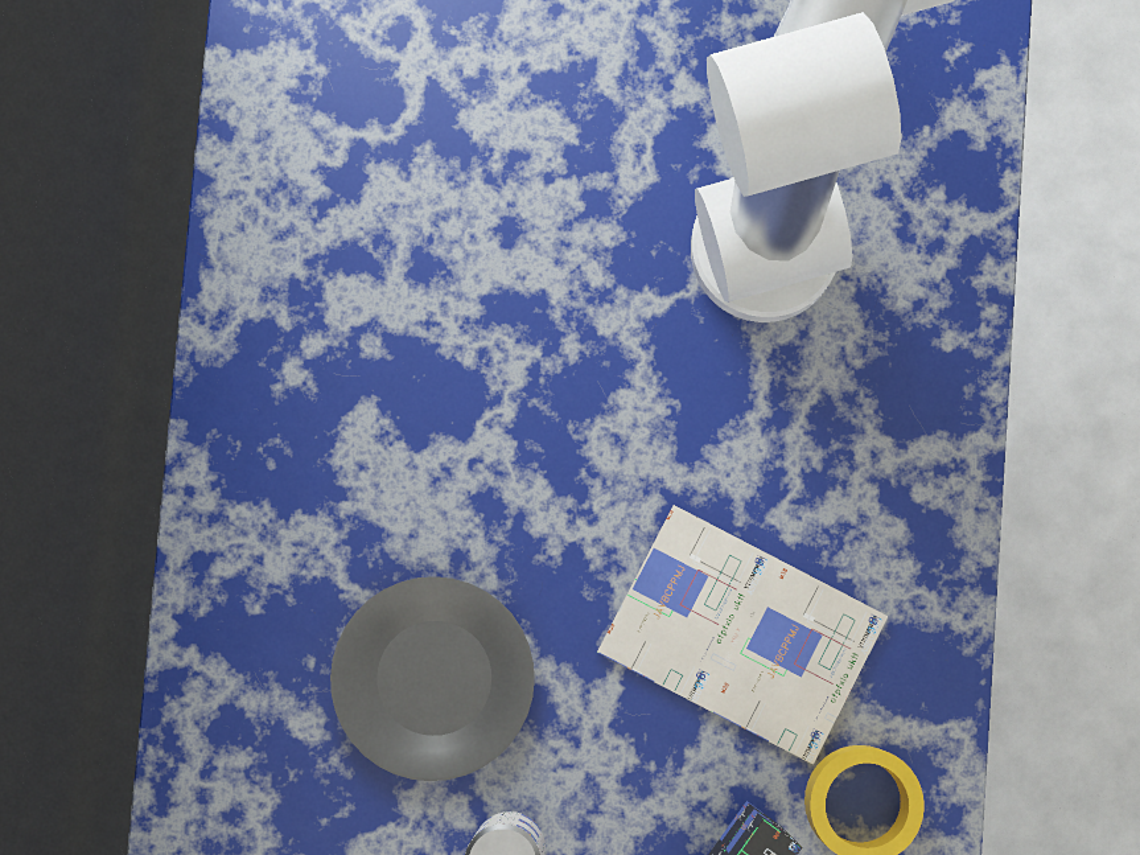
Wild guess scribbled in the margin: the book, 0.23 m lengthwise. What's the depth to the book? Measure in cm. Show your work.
True size: about 22.3 cm
Edge pixels: (636, 579), (849, 690)
Apparent size = sqrt((849 - 636)^2 + (690 - 579)^2) = 240 px
Focal length: about 1820 px
Distance = focal length * true size / apparent size = 1820 * 22.3 / 240 = 169.1 cm
